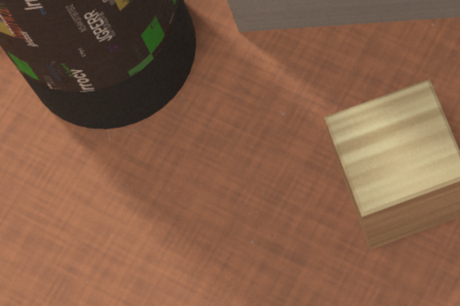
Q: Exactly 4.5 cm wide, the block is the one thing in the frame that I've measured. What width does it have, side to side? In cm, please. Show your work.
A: Actual span = 4.5 cm (given)
Answer: 4.5 cm
